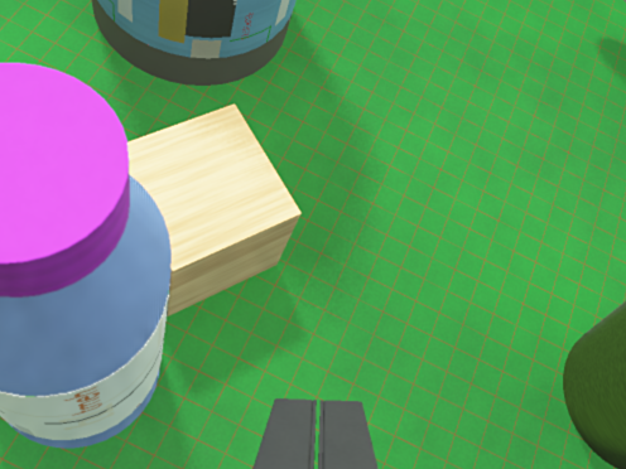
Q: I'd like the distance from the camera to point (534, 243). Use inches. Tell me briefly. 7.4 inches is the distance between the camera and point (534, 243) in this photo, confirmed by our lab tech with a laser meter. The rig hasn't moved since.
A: Using the given value, 7.4 inches.
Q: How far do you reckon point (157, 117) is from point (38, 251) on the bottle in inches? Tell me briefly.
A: Straight line: 4.5 inches.
